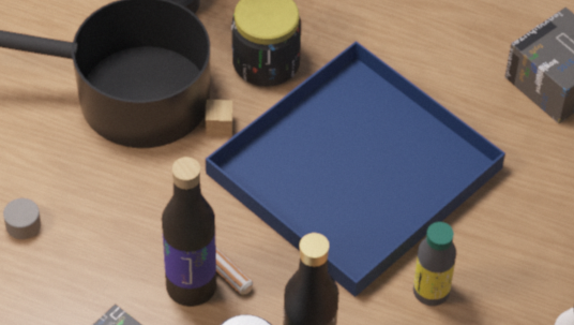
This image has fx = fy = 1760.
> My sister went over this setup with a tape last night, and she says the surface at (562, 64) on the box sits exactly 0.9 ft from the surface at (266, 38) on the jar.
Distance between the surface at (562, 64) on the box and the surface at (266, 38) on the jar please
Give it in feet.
0.9 ft
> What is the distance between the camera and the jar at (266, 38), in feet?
5.3 ft
